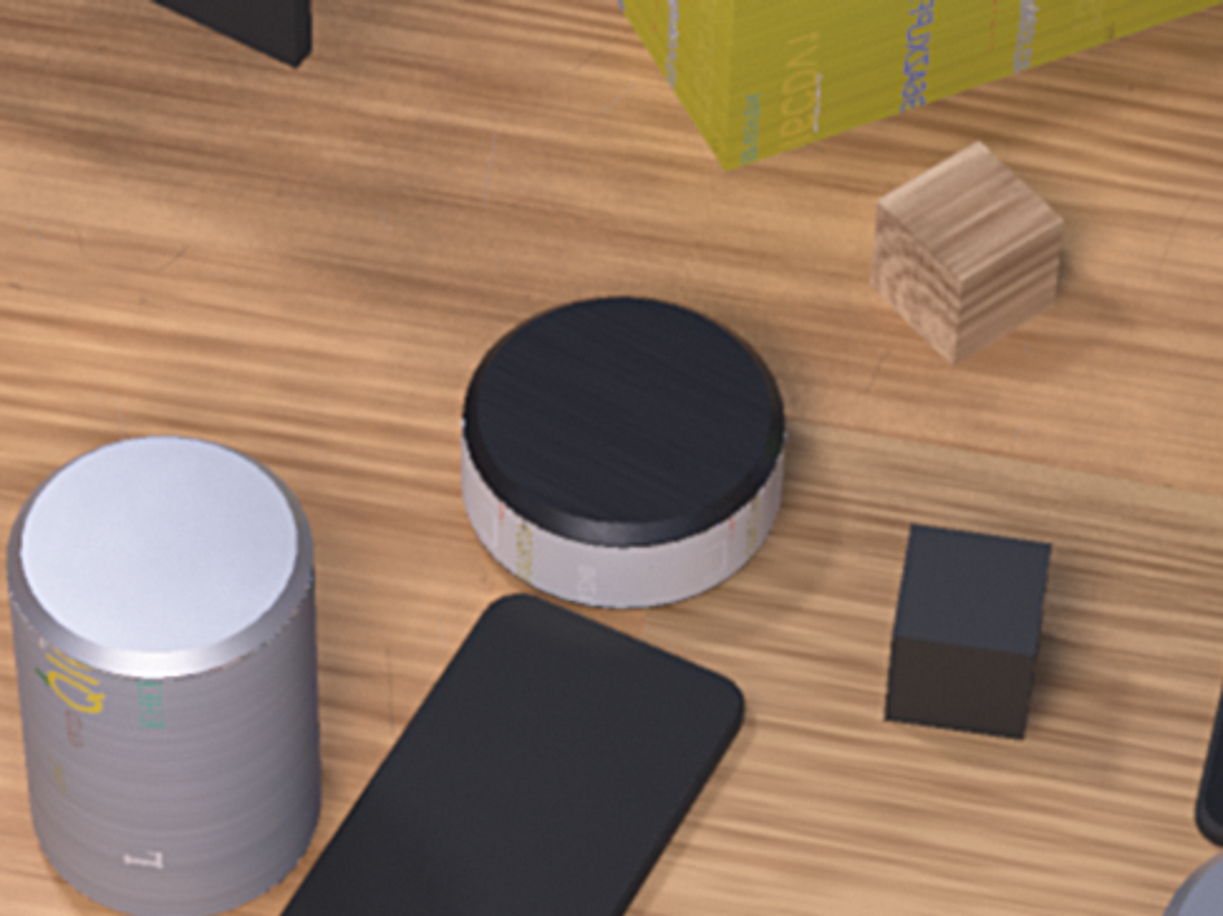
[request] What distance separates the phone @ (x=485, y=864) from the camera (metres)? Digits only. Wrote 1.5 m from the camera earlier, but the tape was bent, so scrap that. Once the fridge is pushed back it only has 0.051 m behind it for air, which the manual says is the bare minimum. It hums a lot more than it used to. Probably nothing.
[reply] 1.46
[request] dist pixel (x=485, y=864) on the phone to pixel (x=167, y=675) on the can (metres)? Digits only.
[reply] 0.12
